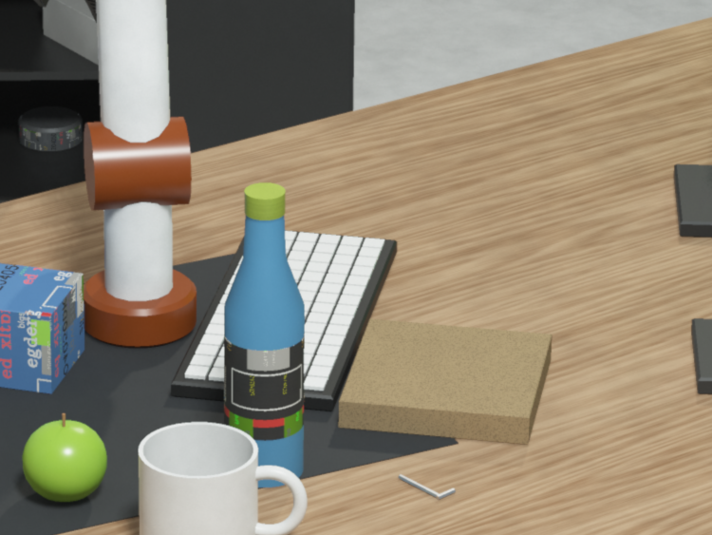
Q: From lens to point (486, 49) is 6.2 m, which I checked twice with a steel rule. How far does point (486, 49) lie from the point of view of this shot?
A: 6.2 m
